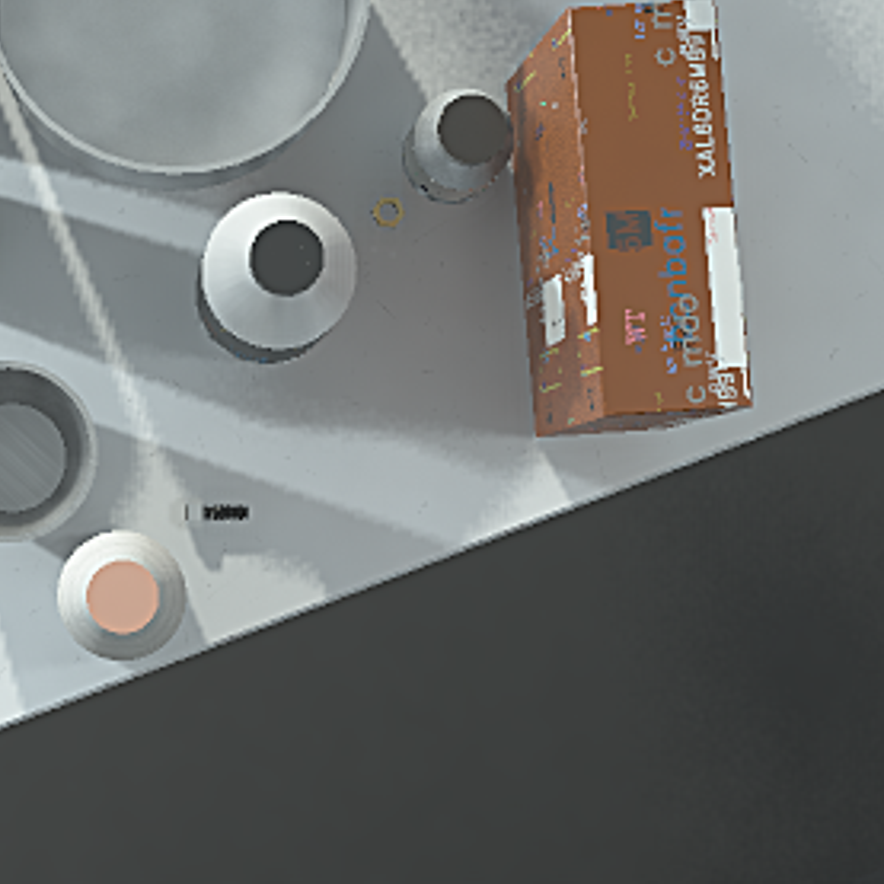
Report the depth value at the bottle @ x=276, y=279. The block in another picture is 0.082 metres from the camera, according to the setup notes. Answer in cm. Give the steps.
Actual span ≈ 6.2 cm
Edge pixels: (219, 224), (325, 330)
Span in the image = √((325 - 219)² + (330 - 224)²) = 150 px
Focal length ≈ 3560 px
Distance = focal length · actual span / span in the image = 3560 · 6.2 / 150 = 147.1 cm
